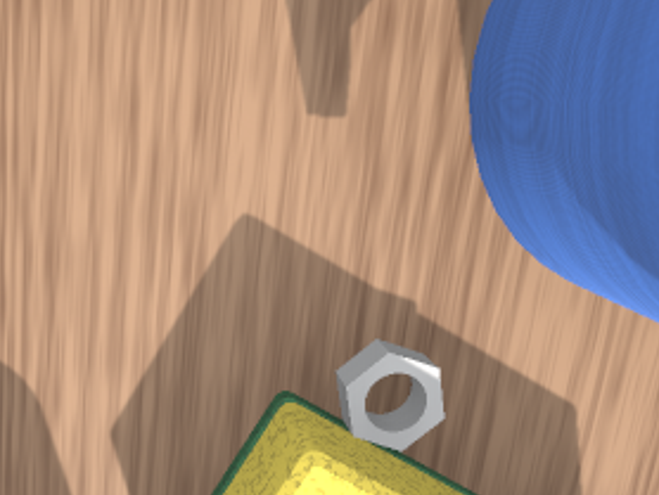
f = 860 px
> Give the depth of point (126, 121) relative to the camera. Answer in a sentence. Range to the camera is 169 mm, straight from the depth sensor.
Point (126, 121) sits 169 mm from the camera.
